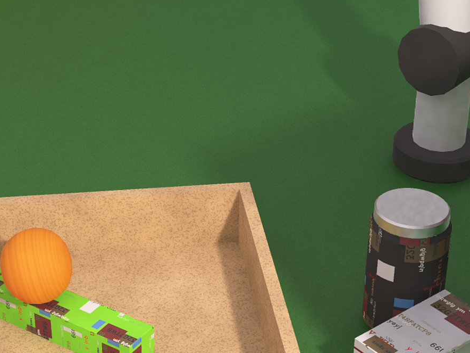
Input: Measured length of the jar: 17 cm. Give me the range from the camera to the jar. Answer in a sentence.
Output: The distance between the lens and the jar is 160.8 cm.
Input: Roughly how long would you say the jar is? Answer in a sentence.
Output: The longest visible dimension of the jar is 17 cm.
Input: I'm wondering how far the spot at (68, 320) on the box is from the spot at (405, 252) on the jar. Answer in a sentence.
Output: The direct distance between the spot at (405, 252) on the jar and the spot at (68, 320) on the box works out to 46.7 cm.
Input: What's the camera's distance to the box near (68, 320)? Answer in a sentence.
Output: The scene depth at the box near (68, 320) is 164.1 cm.
